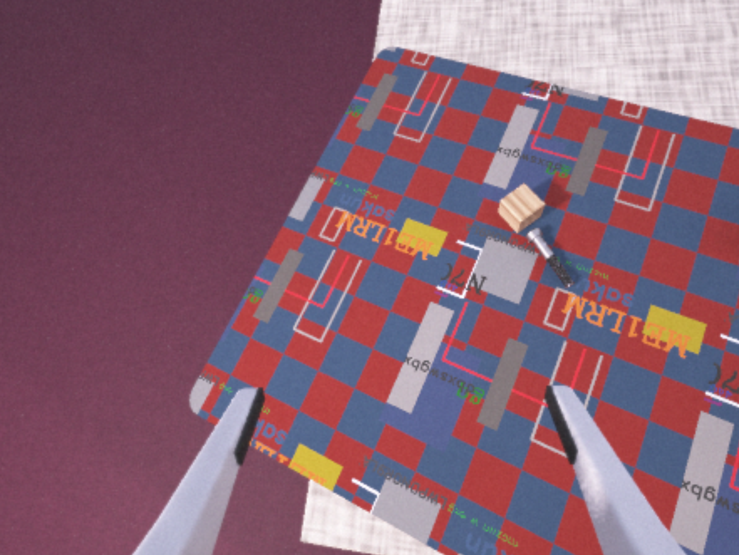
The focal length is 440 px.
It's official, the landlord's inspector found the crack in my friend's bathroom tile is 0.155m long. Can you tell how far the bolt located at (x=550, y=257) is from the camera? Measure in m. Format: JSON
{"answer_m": 0.336}
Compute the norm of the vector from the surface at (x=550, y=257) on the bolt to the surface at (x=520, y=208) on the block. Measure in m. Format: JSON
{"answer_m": 0.044}
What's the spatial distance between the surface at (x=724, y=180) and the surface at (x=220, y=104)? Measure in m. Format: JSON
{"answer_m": 1.256}
